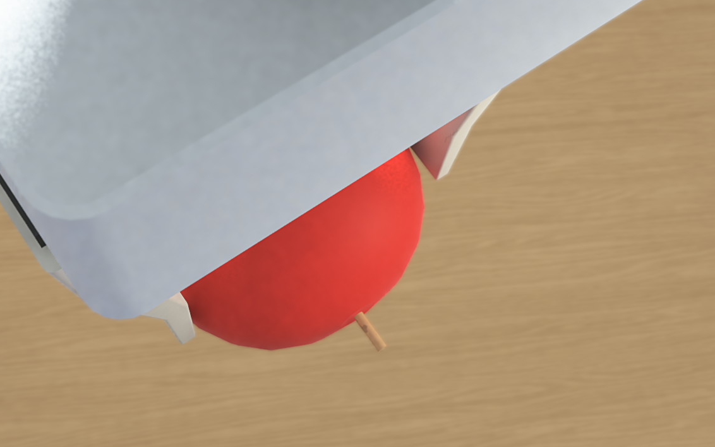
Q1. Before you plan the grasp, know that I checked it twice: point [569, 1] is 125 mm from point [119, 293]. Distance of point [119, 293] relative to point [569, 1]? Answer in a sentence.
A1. The Euclidean distance from point [569, 1] to point [119, 293] measures 125 mm.

